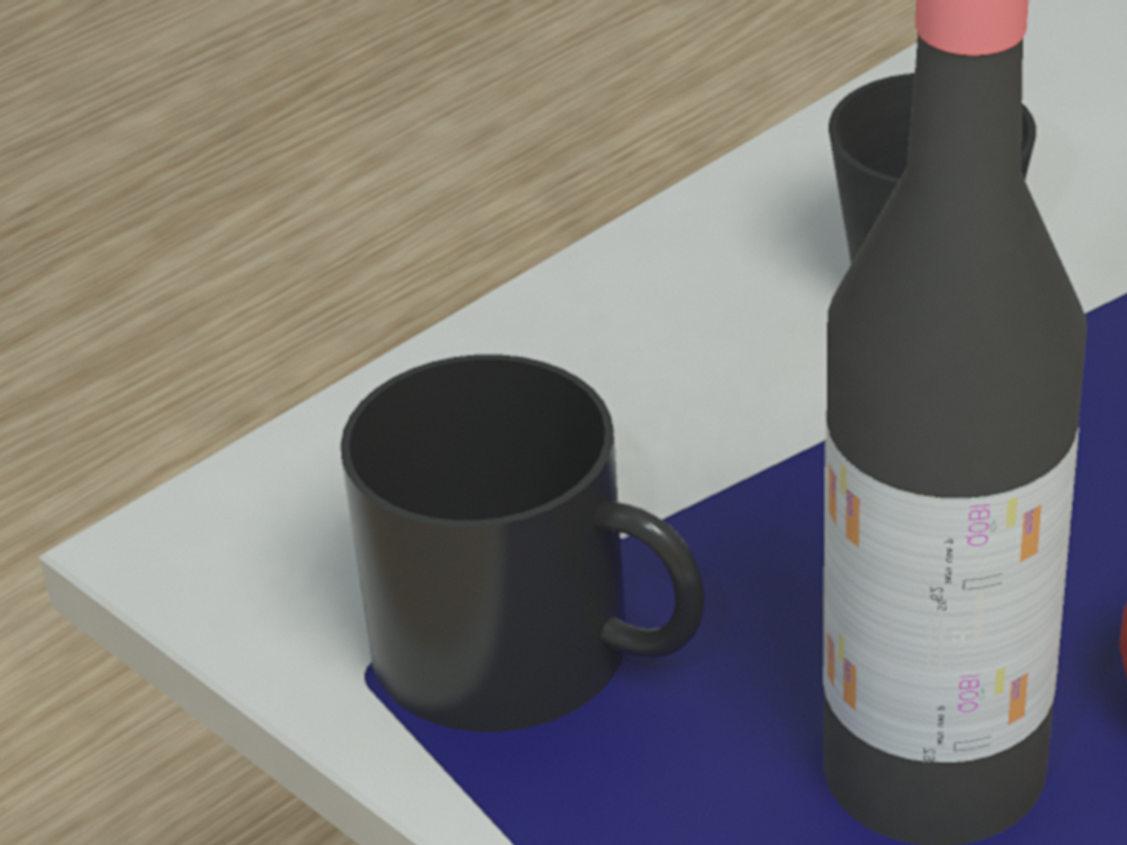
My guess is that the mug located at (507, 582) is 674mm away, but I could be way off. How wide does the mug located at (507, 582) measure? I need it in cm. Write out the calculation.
Depth: about 89.6 cm
Edge pixels: (364, 612), (616, 467)
Size in the image = sqrt((616 - 364)^2 + (612 - 467)^2) = 291 px
Focal length: about 2690 px
Actual size = depth * size in the image / focal length = 89.6 * 291 / 2690 = 9.7 cm
